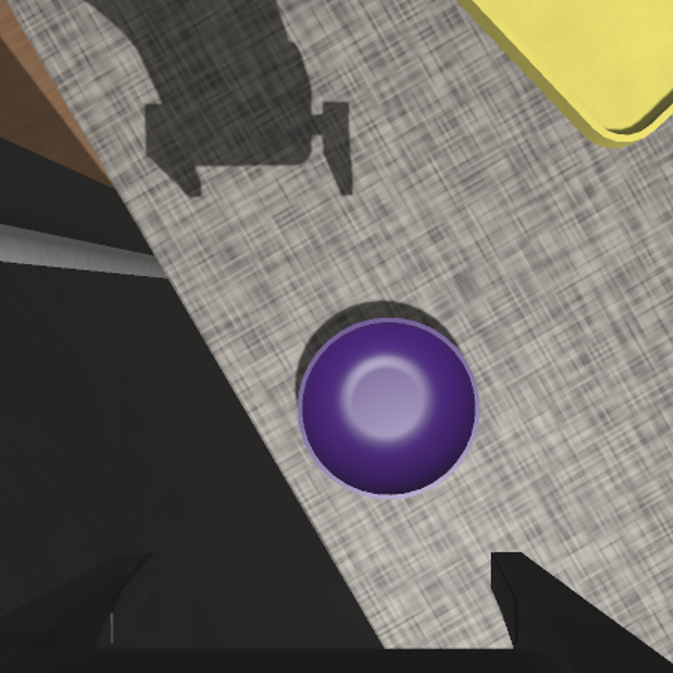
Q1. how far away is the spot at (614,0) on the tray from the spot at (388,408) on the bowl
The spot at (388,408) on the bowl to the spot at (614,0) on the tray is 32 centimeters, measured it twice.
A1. 32 centimeters

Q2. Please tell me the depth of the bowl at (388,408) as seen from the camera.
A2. 48.6 centimeters

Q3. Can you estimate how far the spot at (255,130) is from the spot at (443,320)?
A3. 18.5 centimeters

